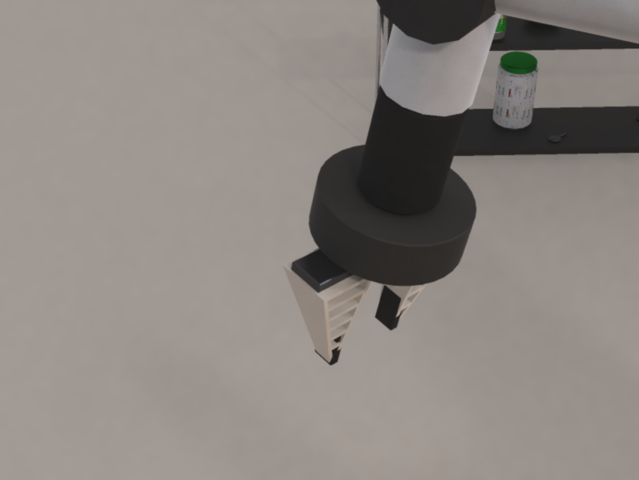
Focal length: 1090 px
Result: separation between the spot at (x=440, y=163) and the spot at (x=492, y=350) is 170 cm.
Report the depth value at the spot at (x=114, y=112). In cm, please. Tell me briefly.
The depth is 306 cm.

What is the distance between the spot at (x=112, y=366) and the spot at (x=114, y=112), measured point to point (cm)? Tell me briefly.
It comes to 103 cm.

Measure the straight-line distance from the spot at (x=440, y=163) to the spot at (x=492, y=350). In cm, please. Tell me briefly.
You said it's 170 cm.

